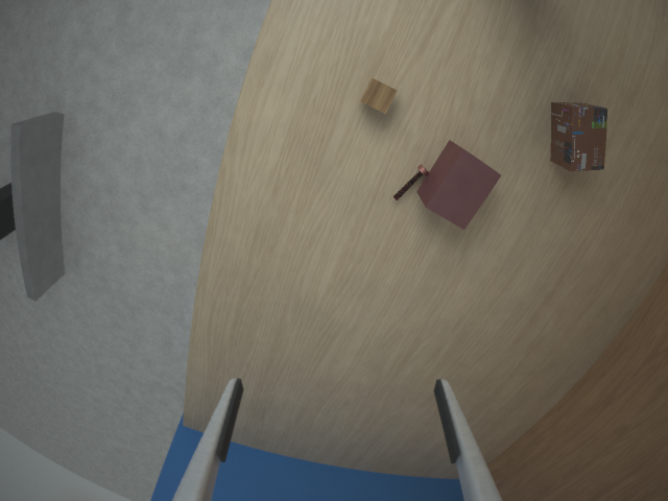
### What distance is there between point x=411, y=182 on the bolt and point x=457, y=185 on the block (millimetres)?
A straight line from point x=411, y=182 on the bolt to point x=457, y=185 on the block would be 63mm long.

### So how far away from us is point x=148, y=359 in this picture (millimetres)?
The camera depth at point x=148, y=359 is 1549mm.

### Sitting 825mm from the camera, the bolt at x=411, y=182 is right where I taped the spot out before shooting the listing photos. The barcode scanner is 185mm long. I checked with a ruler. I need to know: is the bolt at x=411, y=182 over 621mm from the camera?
Yes

